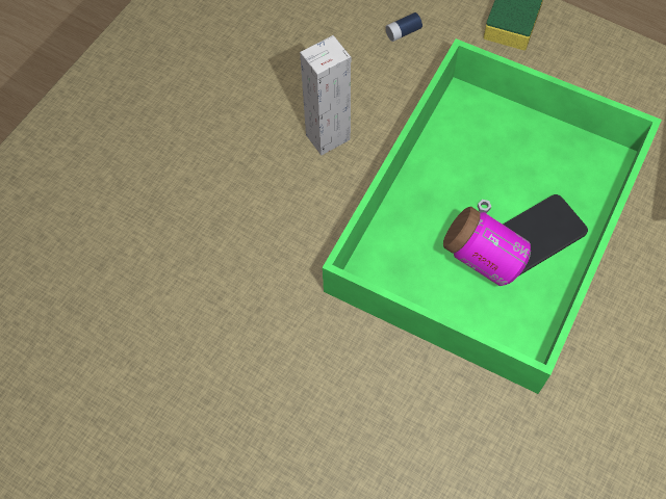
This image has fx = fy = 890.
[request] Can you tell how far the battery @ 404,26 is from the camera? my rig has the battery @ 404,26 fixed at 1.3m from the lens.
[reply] 1.3m.
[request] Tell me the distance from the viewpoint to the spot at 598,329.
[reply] 1.114m.
